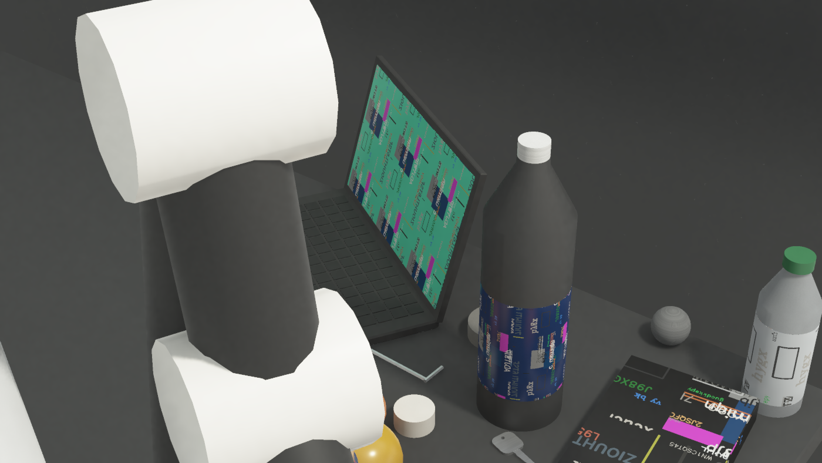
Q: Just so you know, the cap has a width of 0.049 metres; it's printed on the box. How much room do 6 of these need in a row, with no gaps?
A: 0.294 metres
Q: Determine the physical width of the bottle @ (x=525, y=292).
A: About 0.104 metres
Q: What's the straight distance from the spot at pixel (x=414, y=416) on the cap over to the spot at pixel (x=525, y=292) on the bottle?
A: About 0.224 metres
